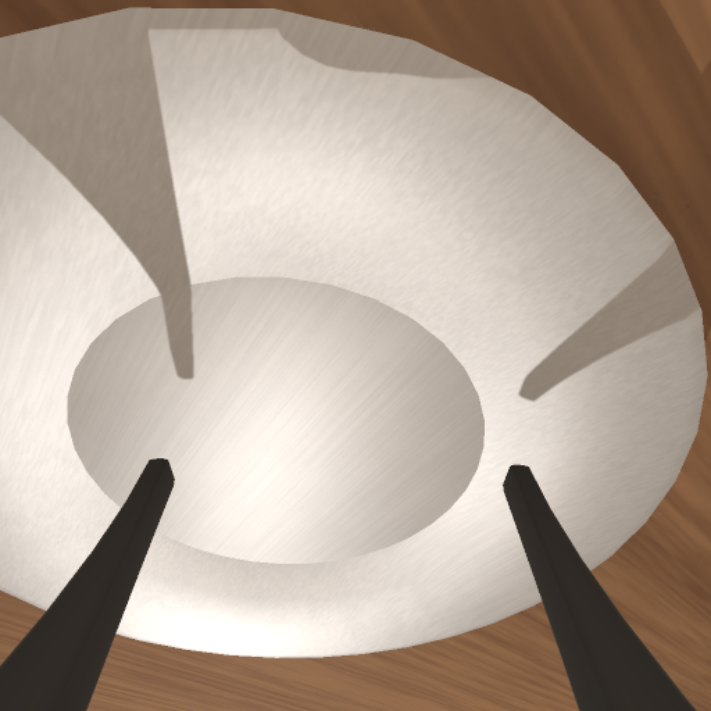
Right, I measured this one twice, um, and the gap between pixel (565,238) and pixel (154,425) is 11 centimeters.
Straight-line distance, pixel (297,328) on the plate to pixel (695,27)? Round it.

9 centimeters

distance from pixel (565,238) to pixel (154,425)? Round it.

11 centimeters

